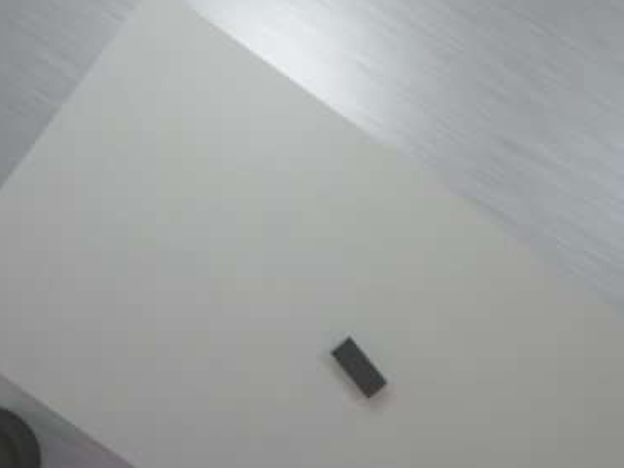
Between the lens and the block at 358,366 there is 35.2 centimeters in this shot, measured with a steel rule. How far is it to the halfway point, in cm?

17.6 centimeters

